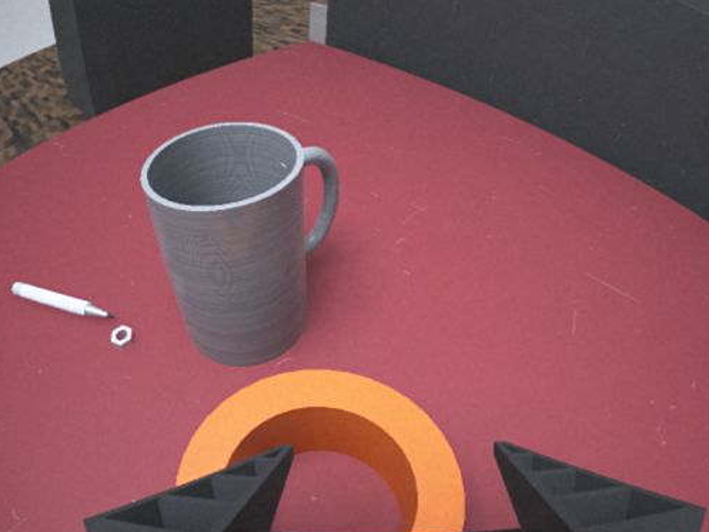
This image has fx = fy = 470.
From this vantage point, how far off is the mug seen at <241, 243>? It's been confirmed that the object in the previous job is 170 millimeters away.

Approximately 194 millimeters.

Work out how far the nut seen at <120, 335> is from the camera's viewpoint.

Approximately 262 millimeters.

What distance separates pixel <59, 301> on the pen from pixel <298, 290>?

Approximately 170 millimeters.

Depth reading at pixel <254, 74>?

Approximately 560 millimeters.

